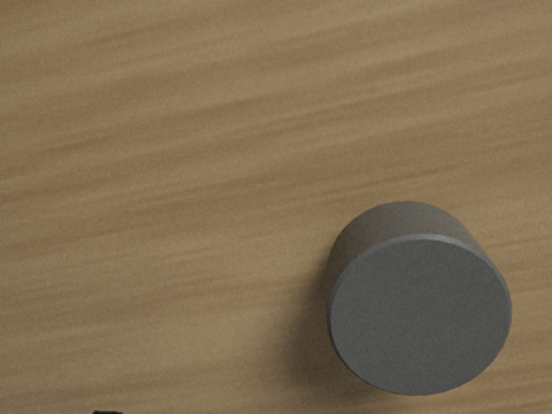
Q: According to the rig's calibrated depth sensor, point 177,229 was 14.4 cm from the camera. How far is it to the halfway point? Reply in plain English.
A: That comes to 7.2 cm.
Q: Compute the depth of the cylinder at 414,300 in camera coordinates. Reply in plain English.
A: In camera coordinates, the cylinder at 414,300 has a depth of 11.4 cm.
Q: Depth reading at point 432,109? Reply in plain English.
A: The depth at point 432,109 is 12.7 cm.
